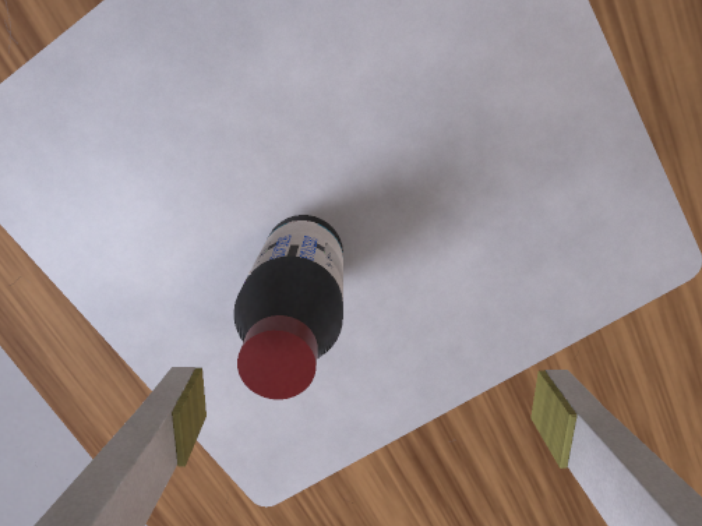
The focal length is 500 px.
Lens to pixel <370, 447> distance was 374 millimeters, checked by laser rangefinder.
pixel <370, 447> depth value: 374 millimeters.
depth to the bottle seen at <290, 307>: 204 millimeters.
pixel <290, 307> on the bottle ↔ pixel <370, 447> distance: 211 millimeters.
